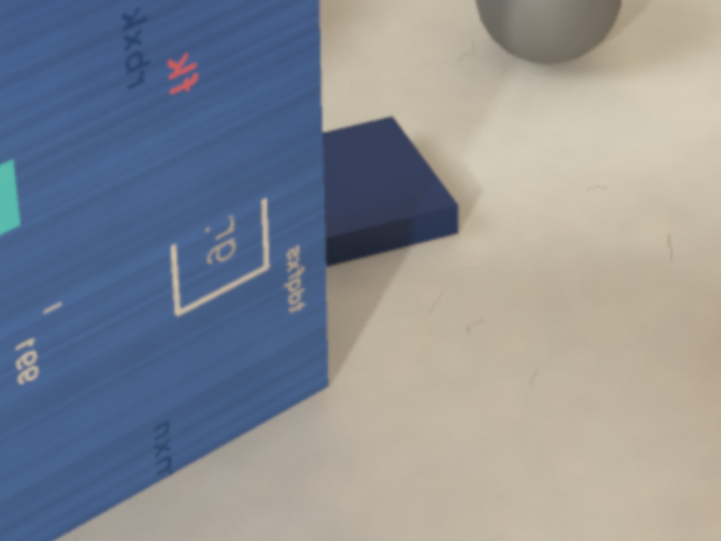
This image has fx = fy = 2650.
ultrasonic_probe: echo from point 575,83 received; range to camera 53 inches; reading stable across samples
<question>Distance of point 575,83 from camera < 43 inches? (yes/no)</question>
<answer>no</answer>
